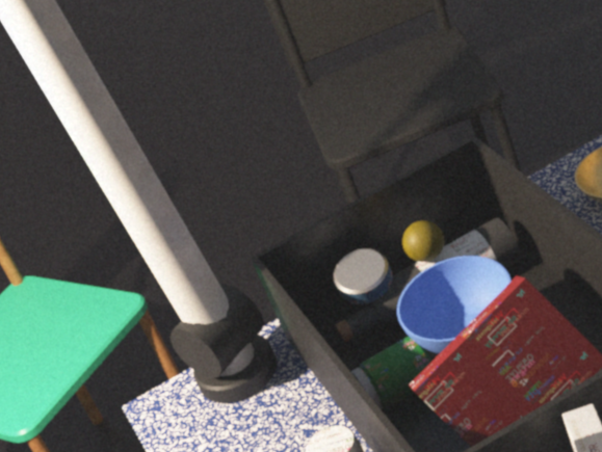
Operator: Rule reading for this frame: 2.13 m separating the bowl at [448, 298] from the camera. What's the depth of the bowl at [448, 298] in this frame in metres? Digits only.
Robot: 2.13
